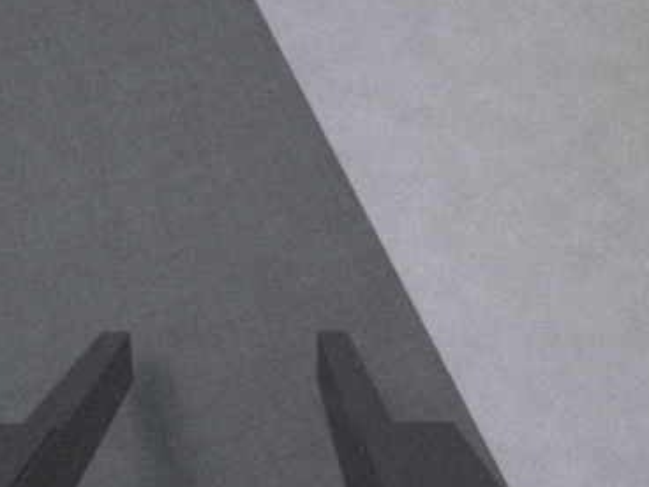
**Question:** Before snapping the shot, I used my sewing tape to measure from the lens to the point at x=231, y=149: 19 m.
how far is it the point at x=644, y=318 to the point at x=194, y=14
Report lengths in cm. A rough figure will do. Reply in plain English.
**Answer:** Looks like 89 cm.

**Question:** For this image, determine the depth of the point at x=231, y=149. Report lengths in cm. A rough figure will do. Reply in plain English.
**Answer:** About 19 cm, going by the photo. Is 19 m a typo?

